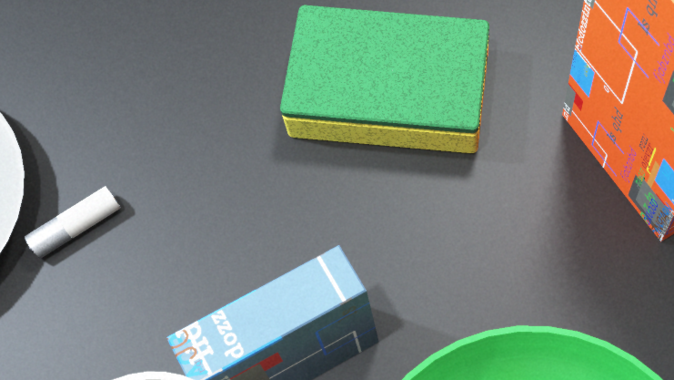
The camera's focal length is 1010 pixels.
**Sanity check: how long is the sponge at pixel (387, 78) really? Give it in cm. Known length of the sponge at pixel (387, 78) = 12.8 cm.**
12.8 cm

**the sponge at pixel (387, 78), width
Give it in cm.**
Approx. 8.9 cm

